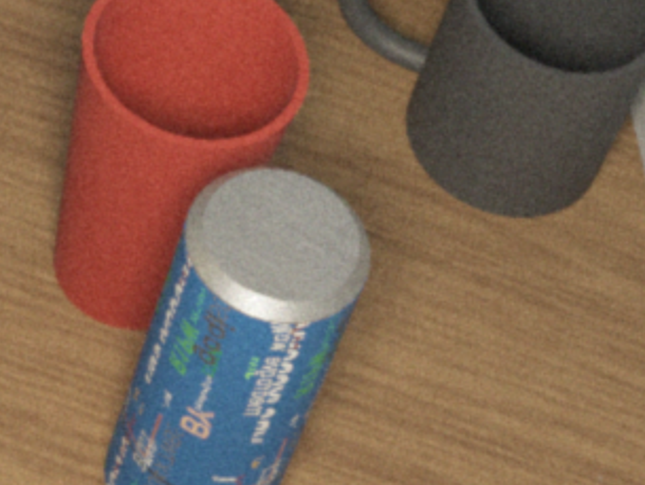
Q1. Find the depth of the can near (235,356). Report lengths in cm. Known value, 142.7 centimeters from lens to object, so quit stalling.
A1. 142.7 cm

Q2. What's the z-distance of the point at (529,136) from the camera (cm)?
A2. 164.6 cm

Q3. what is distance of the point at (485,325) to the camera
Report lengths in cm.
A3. 165.5 cm

